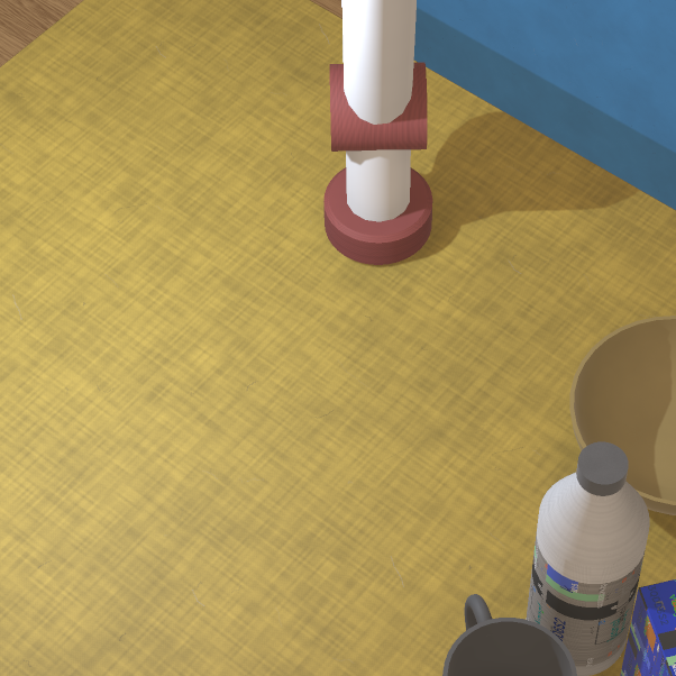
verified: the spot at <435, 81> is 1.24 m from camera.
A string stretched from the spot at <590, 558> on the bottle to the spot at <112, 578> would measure 0.26 m.
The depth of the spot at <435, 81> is 1.24 m.
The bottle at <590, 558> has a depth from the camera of 0.92 m.
